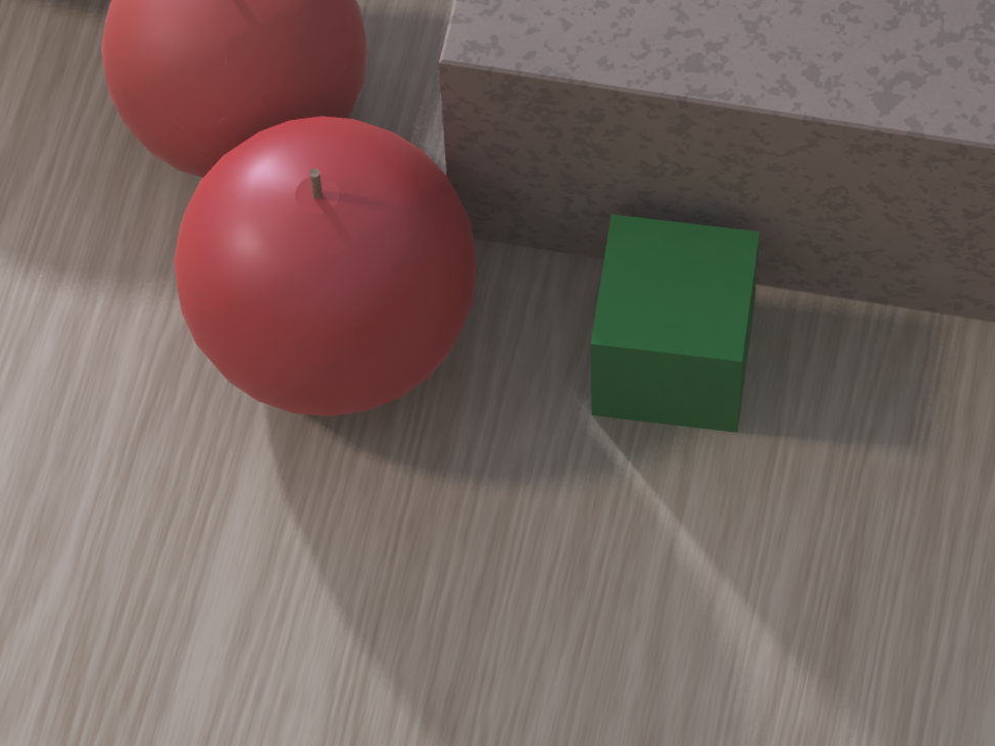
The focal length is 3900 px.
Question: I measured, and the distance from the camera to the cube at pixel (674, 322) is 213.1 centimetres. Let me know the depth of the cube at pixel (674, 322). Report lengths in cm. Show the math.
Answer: Distance from the camera = 213.1 cm (given)
So the depth is 213.1 cm.
